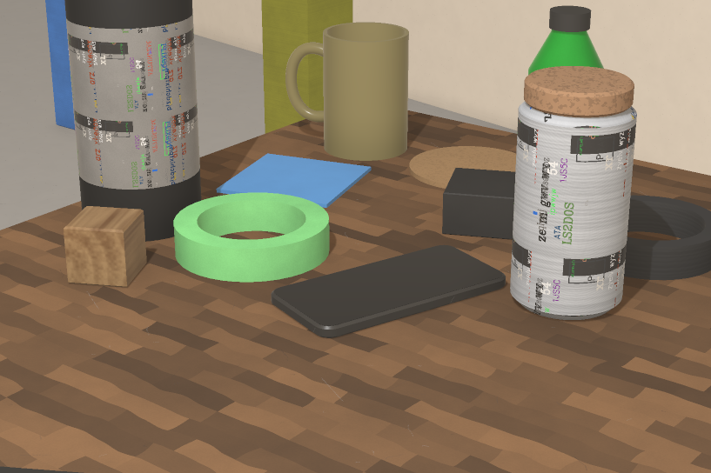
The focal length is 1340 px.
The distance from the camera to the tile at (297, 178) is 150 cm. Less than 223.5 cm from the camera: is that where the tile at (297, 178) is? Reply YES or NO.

YES

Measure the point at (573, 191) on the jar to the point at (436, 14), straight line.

489.4 cm

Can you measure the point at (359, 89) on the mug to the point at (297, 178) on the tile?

13.1 cm

